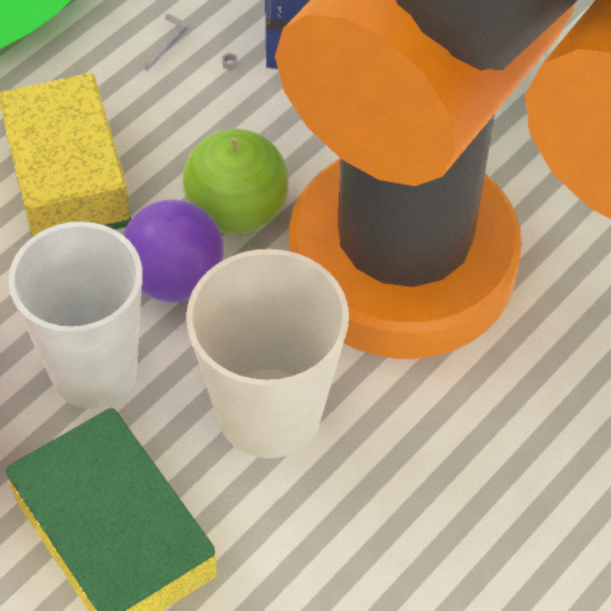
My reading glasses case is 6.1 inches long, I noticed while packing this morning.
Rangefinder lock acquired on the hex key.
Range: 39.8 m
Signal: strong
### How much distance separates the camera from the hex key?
39.8 m can't be right. It looks like about 39.8 inches.

